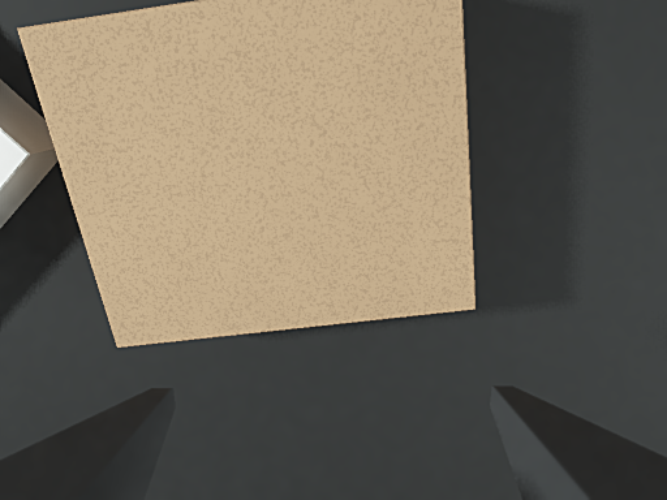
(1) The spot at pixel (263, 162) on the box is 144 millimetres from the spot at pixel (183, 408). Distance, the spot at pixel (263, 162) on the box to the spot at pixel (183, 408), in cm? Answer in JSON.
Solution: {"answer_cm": 14.4}
